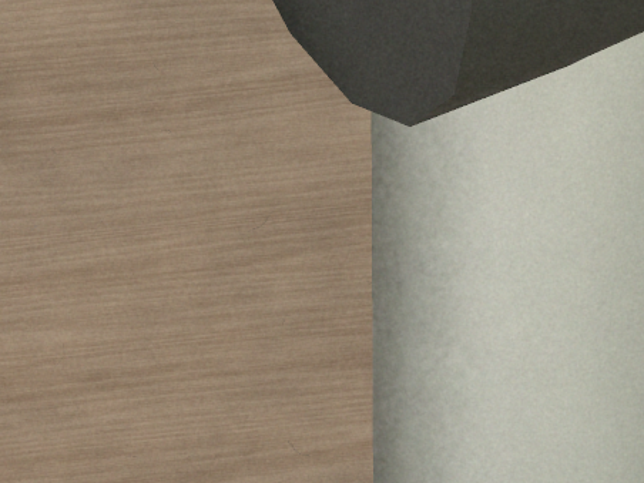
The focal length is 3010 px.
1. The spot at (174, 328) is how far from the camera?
Around 1.063 m
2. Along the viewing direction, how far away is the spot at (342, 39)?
Around 0.512 m
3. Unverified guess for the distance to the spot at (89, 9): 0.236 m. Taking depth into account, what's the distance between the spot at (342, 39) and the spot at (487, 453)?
Around 0.106 m
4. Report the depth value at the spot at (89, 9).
Around 1.196 m
